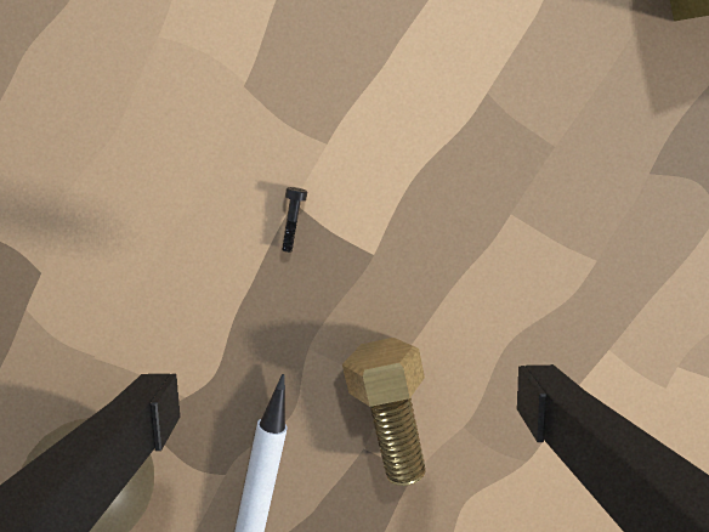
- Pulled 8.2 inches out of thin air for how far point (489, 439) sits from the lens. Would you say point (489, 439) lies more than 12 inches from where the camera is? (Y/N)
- N
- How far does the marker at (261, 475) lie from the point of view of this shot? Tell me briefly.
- The camera is 9.3 inches from the marker at (261, 475).
